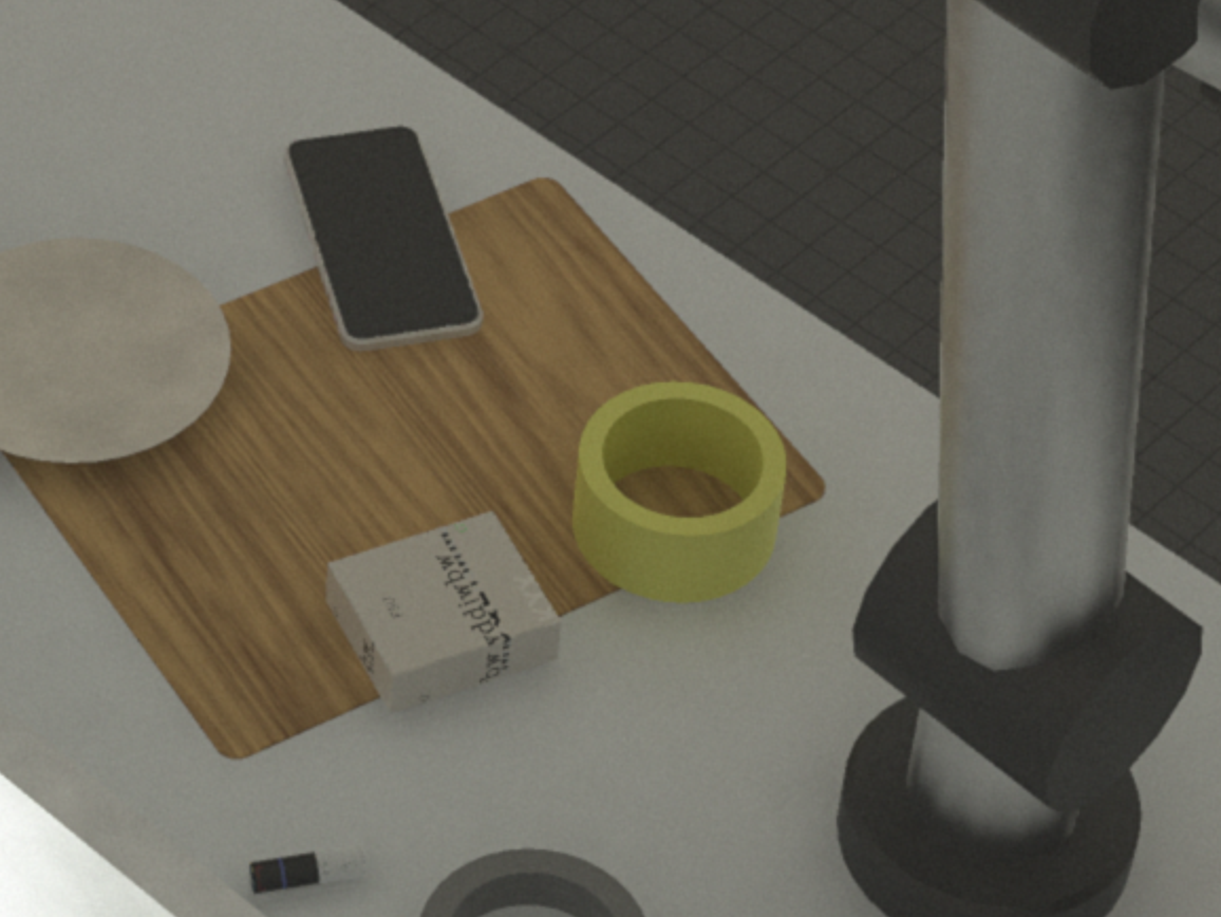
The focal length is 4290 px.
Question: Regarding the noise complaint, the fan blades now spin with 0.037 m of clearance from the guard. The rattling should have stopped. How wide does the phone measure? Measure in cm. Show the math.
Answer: Distance ≈ 216.7 cm
Edges: (315, 259), (446, 217)
Apparent size = sqrt((446 - 315)^2 + (259 - 217)^2) = 138 px
True size = distance * apparent size / focal length = 216.7 * 138 / 4290 = 7.0 cm
